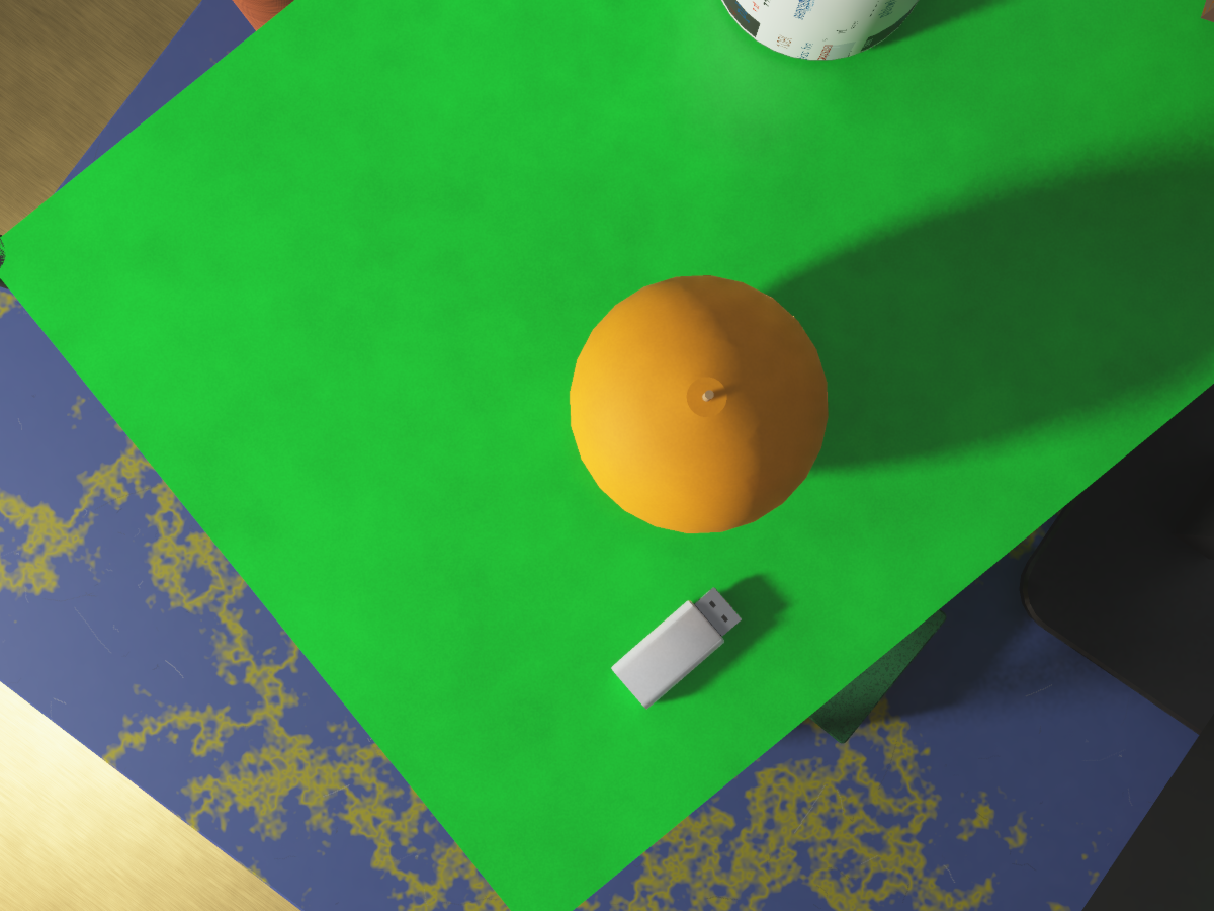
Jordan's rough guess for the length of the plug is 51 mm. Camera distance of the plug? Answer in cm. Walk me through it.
True size ~ 4.3 cm
Endpoints: (628, 688), (727, 602)
Size in the image = sqrt((727 - 628)**2 + (688 - 602)**2) = 131 px
Focal length ~ 1350 px
Distance = focal length * true size / size in the image = 1350 * 4.3 / 131 = 44.3 cm
